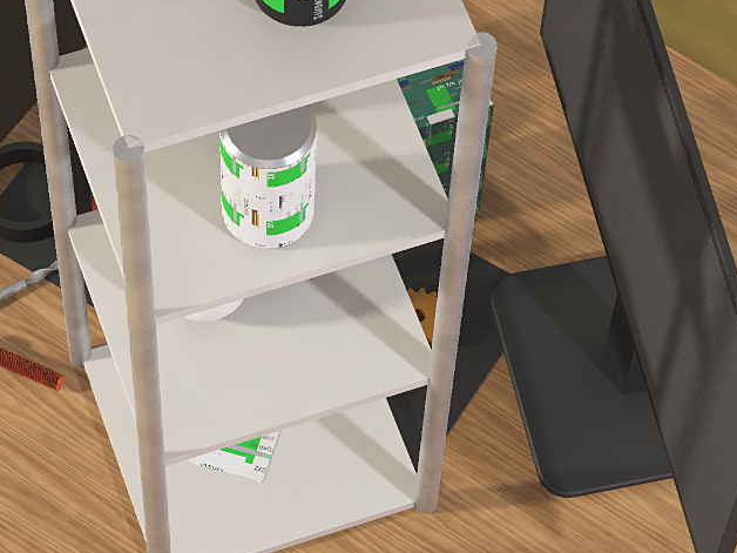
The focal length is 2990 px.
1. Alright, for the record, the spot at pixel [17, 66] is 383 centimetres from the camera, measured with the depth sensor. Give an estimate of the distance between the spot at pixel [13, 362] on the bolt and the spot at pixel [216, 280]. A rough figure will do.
62 centimetres
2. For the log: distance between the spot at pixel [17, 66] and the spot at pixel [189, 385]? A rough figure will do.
123 centimetres
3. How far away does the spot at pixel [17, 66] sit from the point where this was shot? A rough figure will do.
383 centimetres
